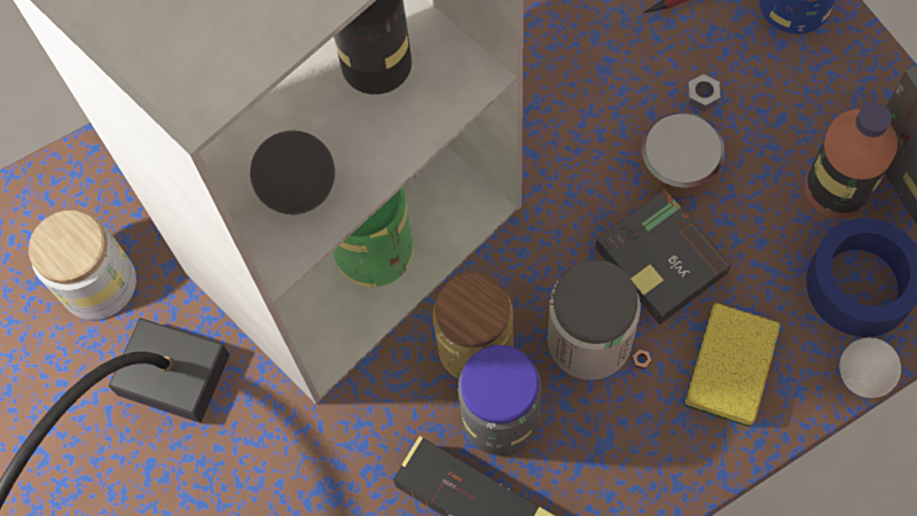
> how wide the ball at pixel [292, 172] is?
0.065 metres
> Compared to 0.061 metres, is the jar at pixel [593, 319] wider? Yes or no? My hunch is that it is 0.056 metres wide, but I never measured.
yes
